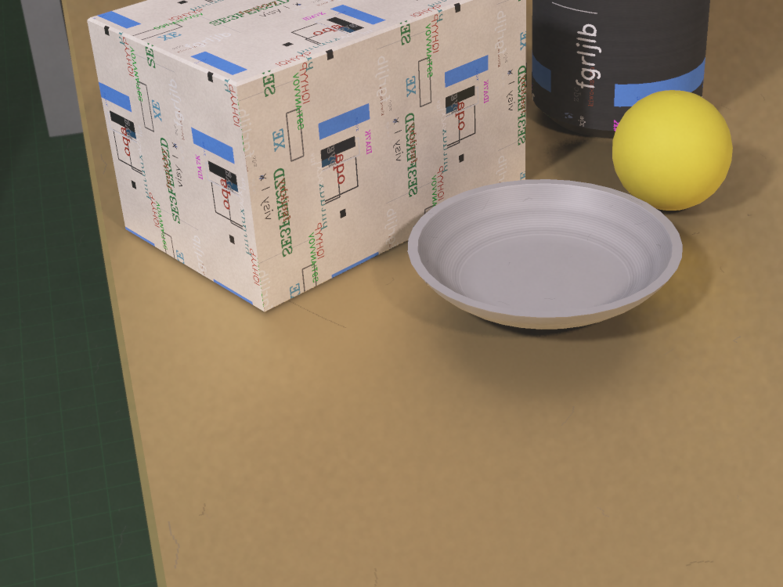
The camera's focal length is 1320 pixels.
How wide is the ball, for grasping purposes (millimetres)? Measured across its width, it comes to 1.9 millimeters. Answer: It looks closer to 39 millimeters, so I'd double-check that 1.9 millimeters.
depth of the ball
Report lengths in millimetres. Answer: 422 millimeters
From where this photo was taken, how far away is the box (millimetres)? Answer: 379 millimeters
